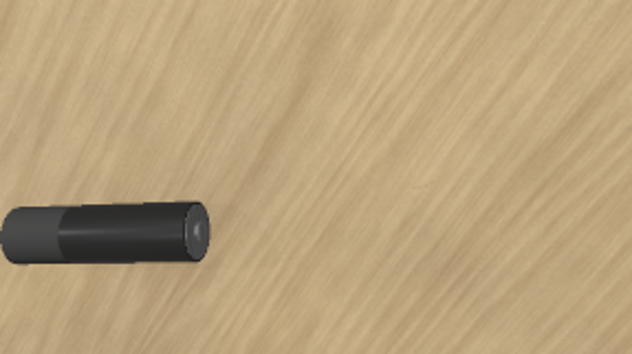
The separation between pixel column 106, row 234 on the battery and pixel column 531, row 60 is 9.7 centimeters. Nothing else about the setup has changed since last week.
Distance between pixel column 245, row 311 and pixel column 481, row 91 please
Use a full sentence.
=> The direct distance between pixel column 245, row 311 and pixel column 481, row 91 works out to 7.7 centimeters.
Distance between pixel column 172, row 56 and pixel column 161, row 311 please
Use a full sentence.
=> Going straight from pixel column 172, row 56 to pixel column 161, row 311 covers 6.5 centimeters.
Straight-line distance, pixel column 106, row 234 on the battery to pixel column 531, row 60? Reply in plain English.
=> Straight-line distance, pixel column 106, row 234 on the battery to pixel column 531, row 60: 9.7 centimeters.
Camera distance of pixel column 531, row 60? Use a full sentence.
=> The depth at pixel column 531, row 60 is 15.1 centimeters.
